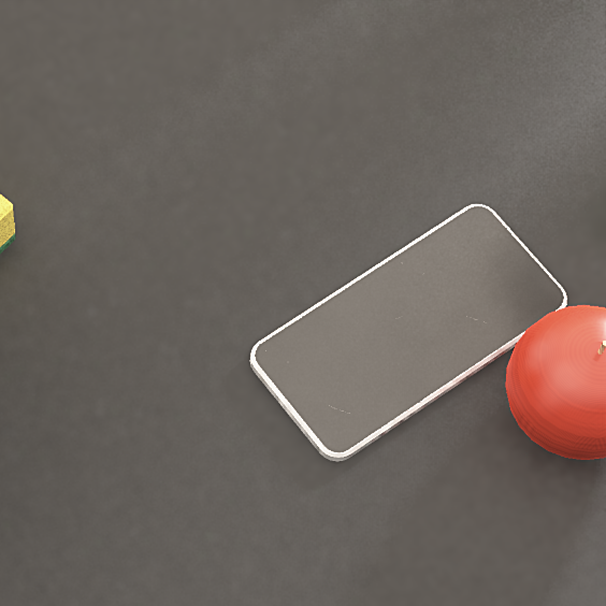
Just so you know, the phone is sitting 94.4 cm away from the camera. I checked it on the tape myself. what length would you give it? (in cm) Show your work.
Distance = 94.4 cm (as stated)
Edges: (287, 411), (527, 249)
Span in pixels = sqrt((527 - 287)**2 + (411 - 249)**2) = 290 px
Focal length ~ 2000 px
Actual span = distance * span in pixels / focal length = 94.4 * 290 / 2000 = 13.7 cm
